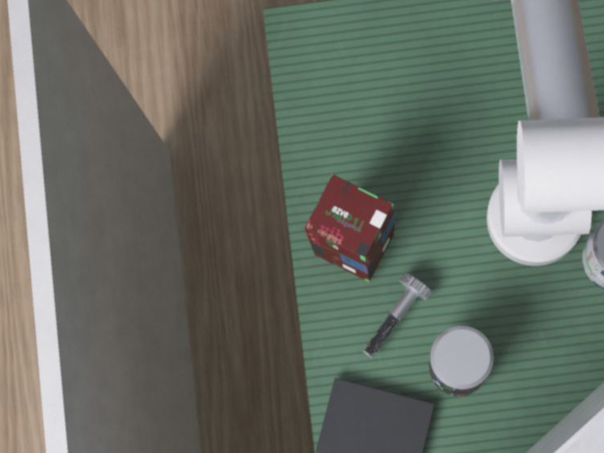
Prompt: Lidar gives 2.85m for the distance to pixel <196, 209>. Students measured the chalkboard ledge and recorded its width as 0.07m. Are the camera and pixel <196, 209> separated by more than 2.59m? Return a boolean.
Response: true

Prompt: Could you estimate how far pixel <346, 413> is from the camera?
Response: It's 1.97m away.

